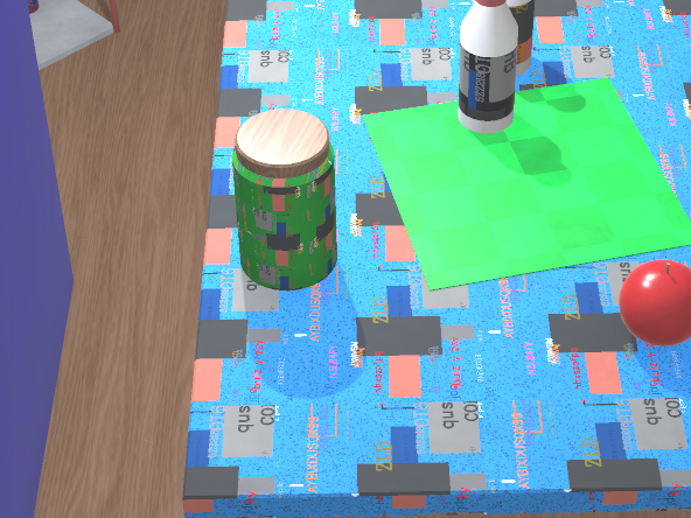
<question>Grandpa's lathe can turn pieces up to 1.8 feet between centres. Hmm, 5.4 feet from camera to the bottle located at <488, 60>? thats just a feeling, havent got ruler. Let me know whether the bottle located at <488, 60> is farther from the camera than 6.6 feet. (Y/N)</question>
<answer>N</answer>
